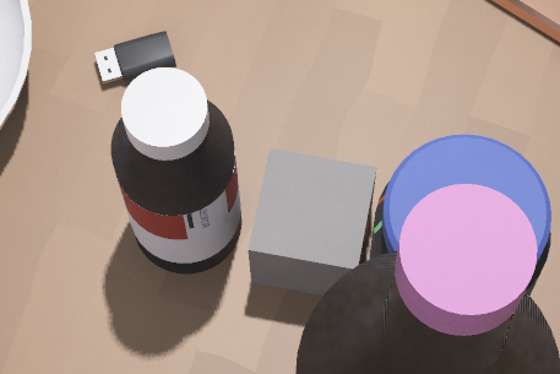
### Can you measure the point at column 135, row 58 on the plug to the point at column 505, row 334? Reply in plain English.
Just about 33.6 cm.

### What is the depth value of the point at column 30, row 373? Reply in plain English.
Roughly 64.6 cm from the viewpoint.

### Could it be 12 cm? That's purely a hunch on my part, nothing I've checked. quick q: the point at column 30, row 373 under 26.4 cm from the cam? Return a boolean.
false

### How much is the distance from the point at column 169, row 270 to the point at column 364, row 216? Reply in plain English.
Looks like 9 cm.

